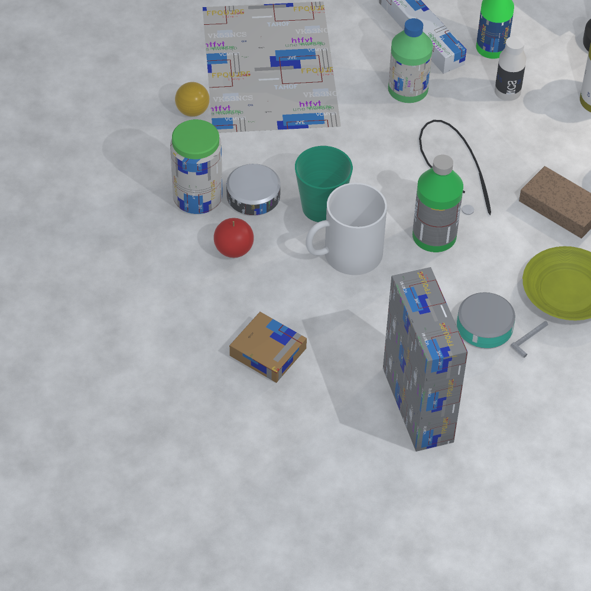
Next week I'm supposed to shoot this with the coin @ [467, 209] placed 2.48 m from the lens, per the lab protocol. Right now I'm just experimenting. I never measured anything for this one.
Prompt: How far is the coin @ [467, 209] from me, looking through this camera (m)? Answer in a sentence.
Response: It's 2.91 m away.

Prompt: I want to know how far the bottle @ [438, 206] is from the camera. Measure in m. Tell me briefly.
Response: Depth: 2.78 m.

